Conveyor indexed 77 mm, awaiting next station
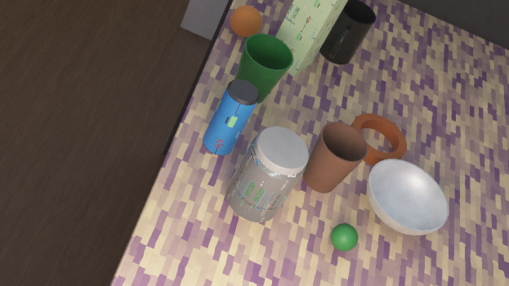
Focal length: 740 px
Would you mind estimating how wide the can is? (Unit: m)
about 0.052m
